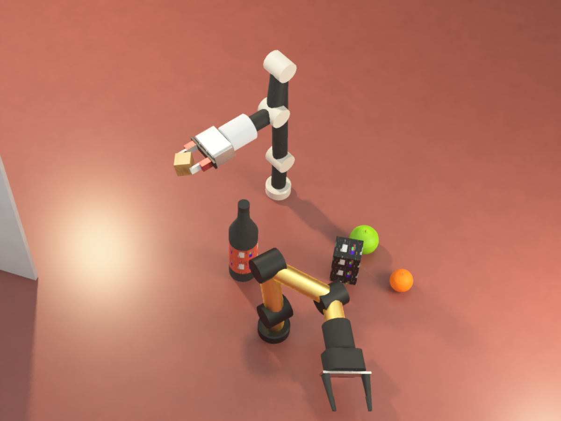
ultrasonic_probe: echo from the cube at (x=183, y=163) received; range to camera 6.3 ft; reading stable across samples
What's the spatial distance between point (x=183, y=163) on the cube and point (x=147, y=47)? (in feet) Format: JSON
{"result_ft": 2.5}
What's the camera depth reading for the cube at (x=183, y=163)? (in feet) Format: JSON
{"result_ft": 6.3}
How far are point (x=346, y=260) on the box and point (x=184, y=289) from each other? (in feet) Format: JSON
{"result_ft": 1.2}
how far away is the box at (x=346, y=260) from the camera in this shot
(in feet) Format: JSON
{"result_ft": 6.8}
